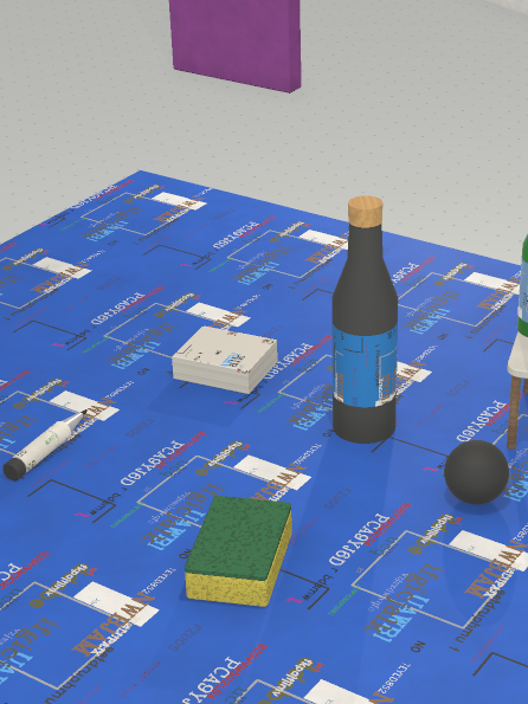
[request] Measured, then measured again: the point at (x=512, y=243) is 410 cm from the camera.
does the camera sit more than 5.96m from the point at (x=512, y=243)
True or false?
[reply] false
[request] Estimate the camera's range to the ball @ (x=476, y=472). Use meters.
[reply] about 1.52m
